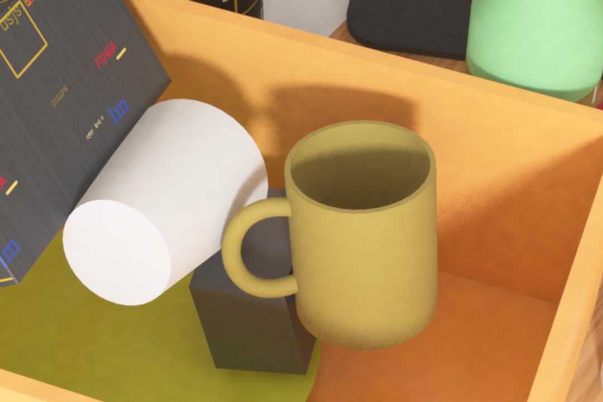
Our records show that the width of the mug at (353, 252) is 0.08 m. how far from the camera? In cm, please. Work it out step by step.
True span = 8.0 cm (as stated)
Endpoints: (223, 237), (436, 234)
Apparent span = √((436 − 223)² + (237 − 234)²) = 213 px
Focal length ≈ 1640 px
Depth = focal length × true span / apparent span = 1640 × 8.0 / 213 = 61.6 cm
